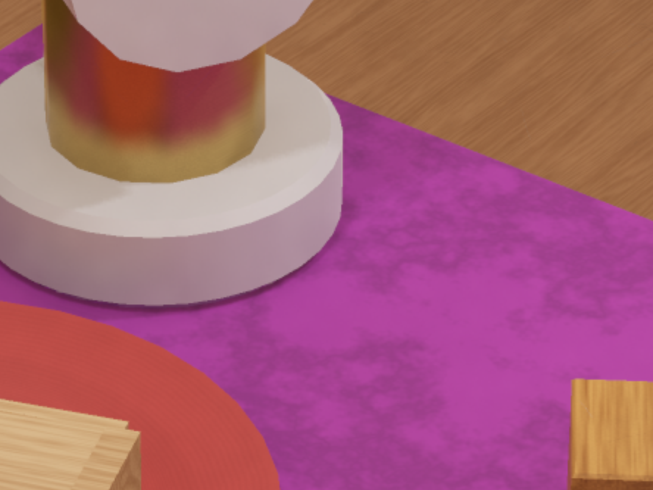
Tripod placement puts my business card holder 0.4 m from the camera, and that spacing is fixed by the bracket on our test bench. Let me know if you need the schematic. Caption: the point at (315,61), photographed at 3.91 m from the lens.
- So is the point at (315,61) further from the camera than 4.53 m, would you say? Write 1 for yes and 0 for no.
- 0
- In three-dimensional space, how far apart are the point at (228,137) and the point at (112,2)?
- 0.12 m
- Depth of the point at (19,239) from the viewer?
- 1.97 m
